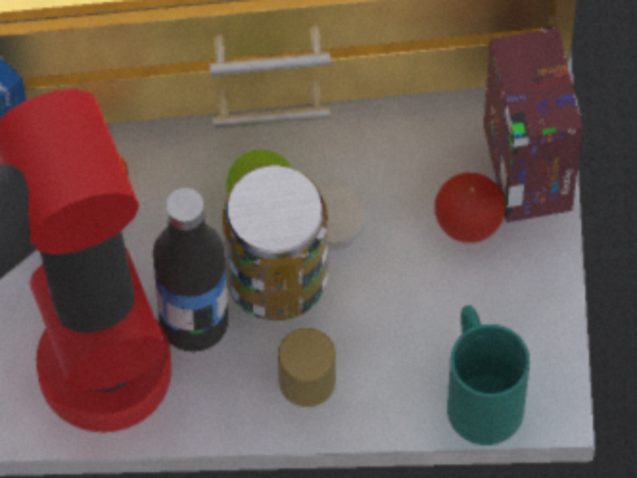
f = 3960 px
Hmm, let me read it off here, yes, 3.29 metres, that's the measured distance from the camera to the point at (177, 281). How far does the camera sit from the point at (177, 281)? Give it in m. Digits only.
3.29

